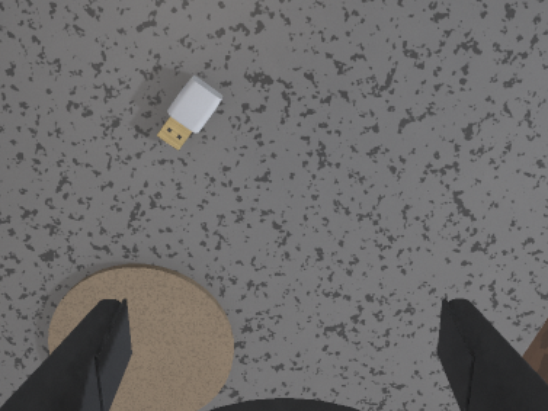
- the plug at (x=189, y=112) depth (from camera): 24.9 cm
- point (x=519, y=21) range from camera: 24.2 cm
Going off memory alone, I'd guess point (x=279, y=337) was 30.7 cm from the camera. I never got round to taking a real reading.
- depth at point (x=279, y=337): 30.5 cm
